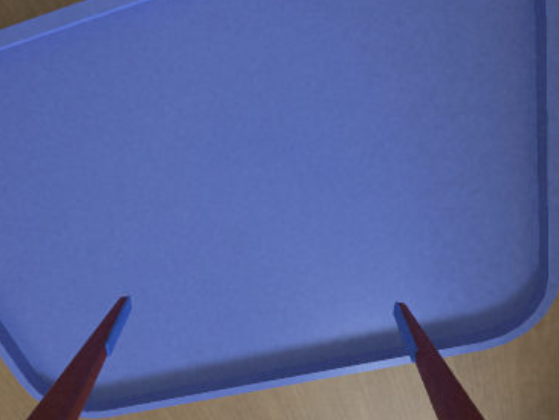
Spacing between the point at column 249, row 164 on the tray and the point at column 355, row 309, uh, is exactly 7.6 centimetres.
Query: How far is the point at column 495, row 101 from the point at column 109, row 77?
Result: It comes to 12.8 centimetres.
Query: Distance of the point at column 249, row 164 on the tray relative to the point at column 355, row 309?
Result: It comes to 7.6 centimetres.
